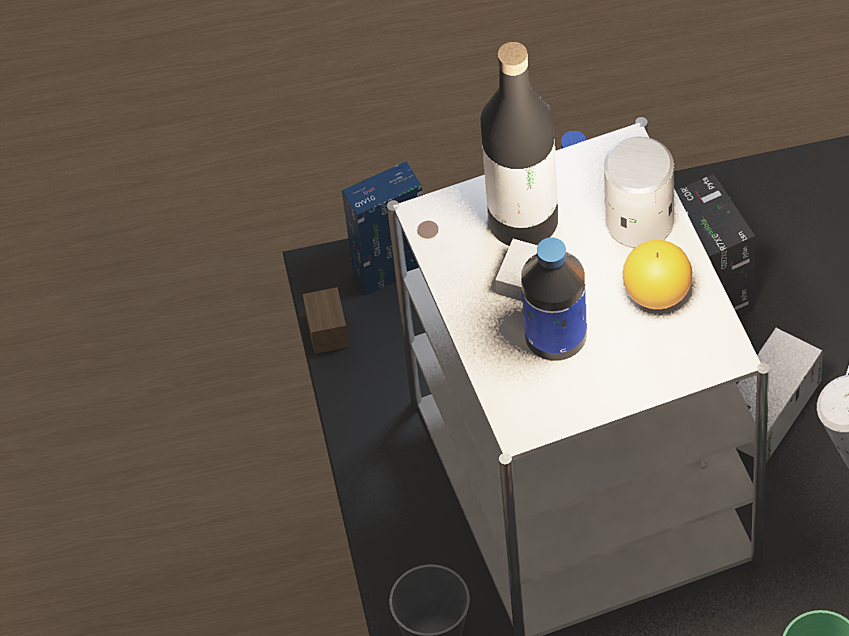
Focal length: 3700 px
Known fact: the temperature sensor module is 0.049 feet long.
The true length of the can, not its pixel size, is 0.4 feet.
